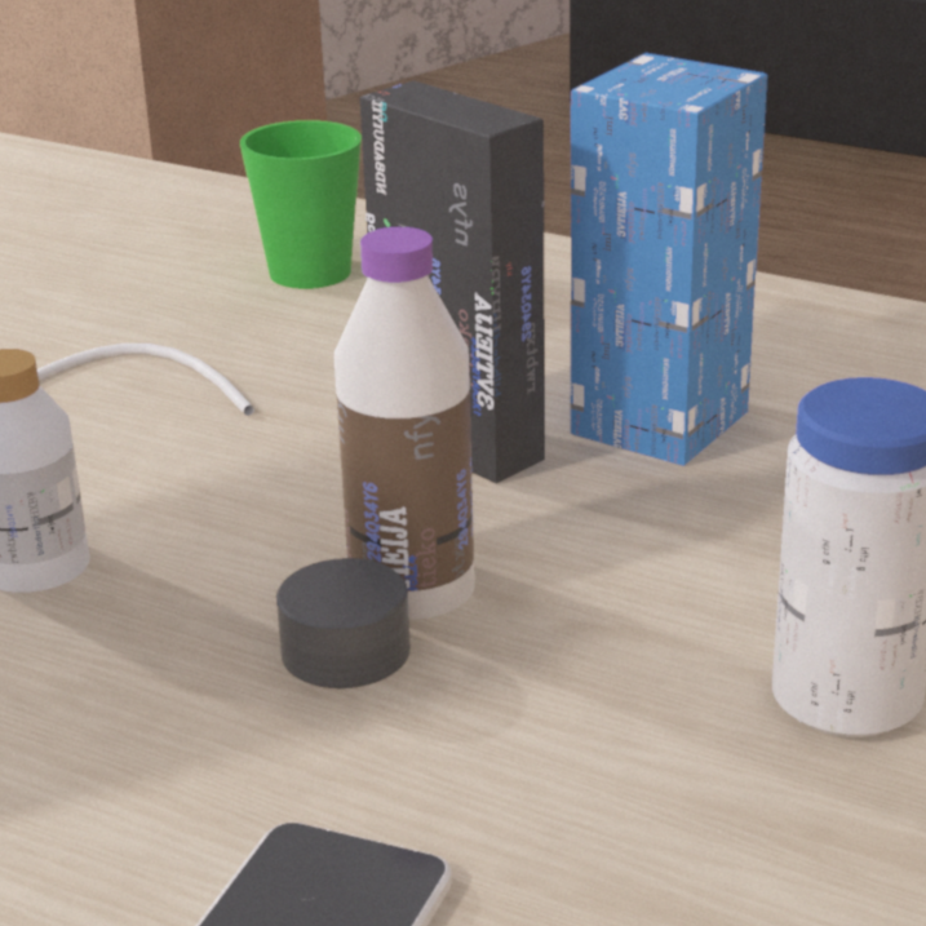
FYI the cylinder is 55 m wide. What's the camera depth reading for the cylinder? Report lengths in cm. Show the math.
55 m can't be right, so I'll go by the picture.
Physical size ≈ 5.5 cm
Endpoints: (279, 627), (408, 619)
Size in the image = √((408 − 279)² + (627 − 619)²) = 129 px
Focal length ≈ 1890 px
Depth = focal length × physical size / size in the image = 1890 × 5.5 / 129 = 80.6 cm
